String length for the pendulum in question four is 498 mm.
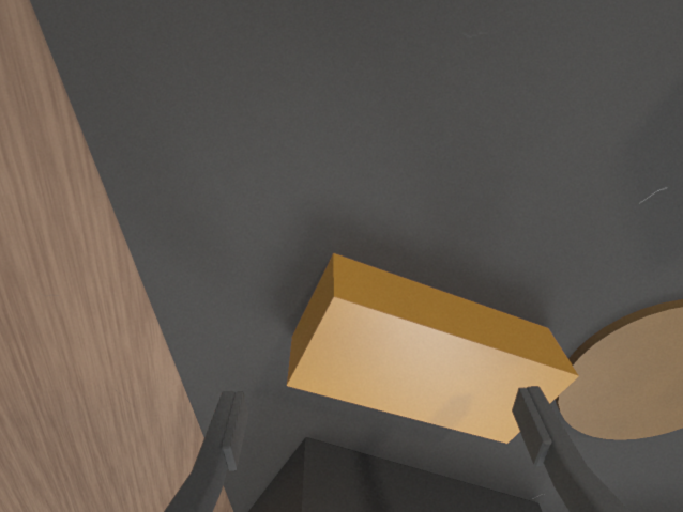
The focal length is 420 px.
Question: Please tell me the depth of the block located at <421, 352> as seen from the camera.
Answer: 140 mm

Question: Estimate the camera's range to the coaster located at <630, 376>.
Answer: 180 mm

